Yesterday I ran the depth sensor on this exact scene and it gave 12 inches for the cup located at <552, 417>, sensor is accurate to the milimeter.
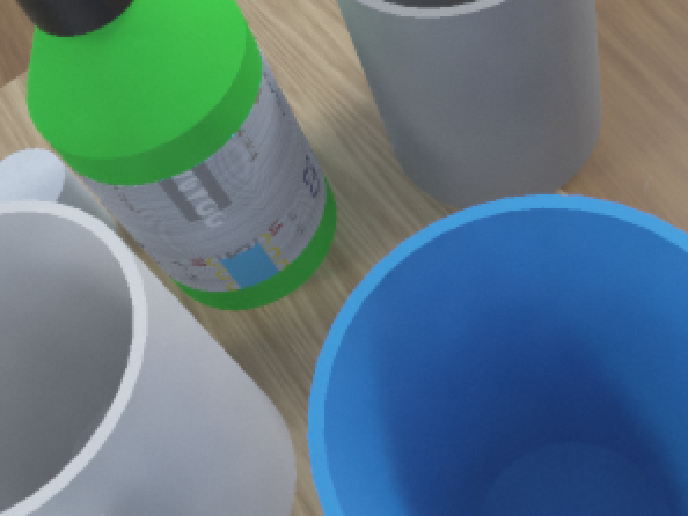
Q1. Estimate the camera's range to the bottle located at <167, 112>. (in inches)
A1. 11 inches

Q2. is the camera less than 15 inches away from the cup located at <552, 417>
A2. yes

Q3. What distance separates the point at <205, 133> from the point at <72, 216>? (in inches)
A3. 2 inches

